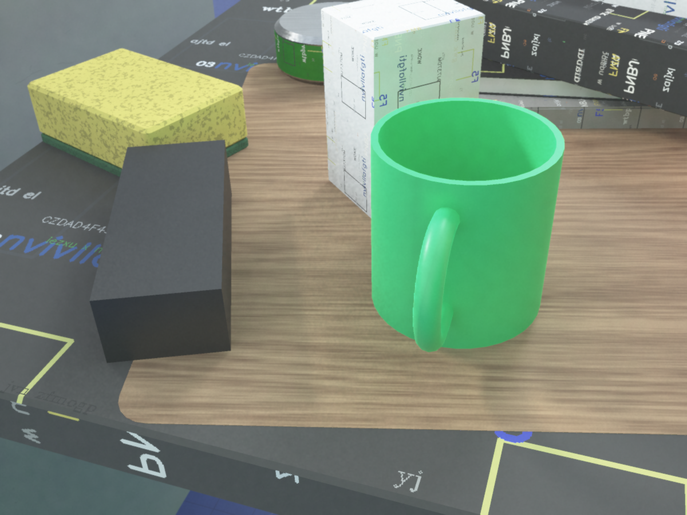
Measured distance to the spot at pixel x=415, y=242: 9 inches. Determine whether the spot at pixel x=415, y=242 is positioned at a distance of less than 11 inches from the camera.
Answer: yes
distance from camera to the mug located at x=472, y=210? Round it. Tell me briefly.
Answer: The distance between the lens and the mug located at x=472, y=210 is 9 inches.
